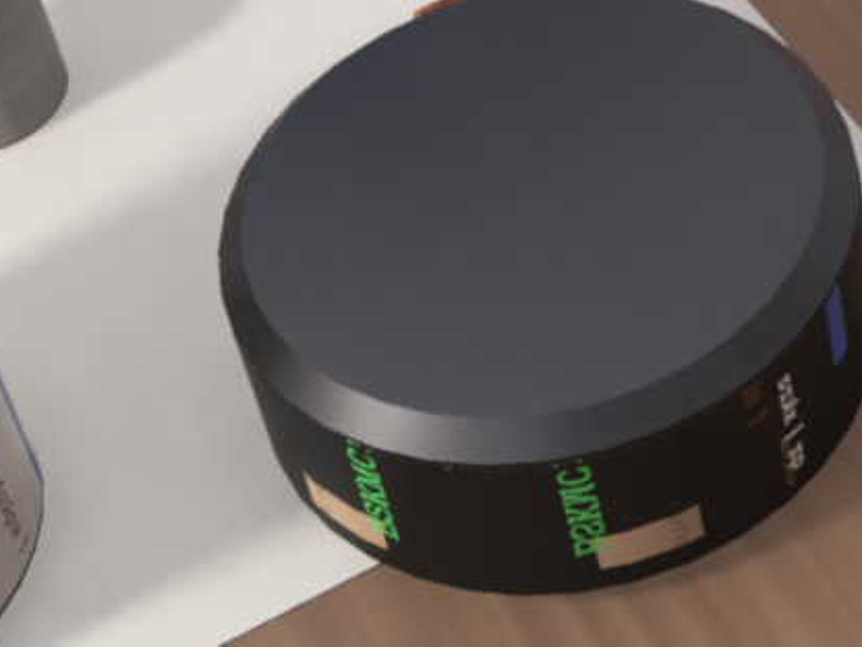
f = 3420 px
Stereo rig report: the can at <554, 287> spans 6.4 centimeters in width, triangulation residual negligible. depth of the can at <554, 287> 33.7 centimeters.
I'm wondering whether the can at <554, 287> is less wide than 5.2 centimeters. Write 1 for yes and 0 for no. 0
